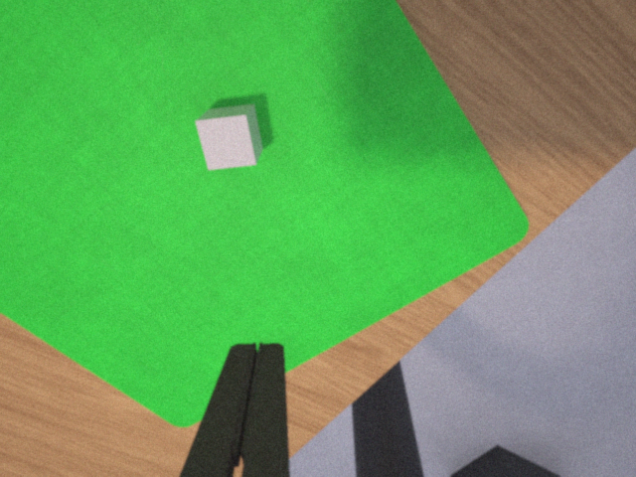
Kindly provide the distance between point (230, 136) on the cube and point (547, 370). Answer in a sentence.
I'd say 1357 mm.
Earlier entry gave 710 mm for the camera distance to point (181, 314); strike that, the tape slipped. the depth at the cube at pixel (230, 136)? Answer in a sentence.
I'd say 196 mm.
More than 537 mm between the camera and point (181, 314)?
nope
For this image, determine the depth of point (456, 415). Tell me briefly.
Roughly 1346 mm.
